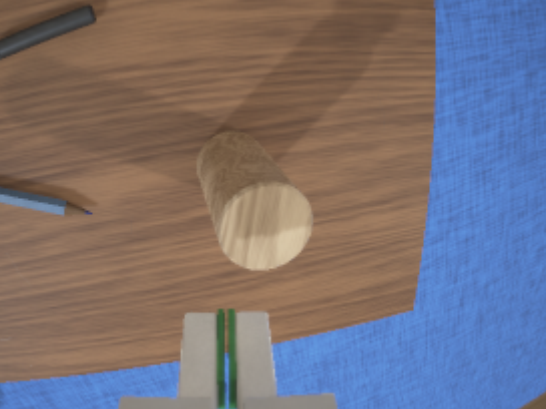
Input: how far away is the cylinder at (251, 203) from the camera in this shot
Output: ~12.5 cm.
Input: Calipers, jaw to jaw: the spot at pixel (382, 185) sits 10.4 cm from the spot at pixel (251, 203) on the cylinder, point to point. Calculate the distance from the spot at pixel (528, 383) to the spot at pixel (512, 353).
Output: ~7.6 cm.
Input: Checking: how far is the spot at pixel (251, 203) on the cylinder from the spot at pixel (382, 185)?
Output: 10.4 cm.
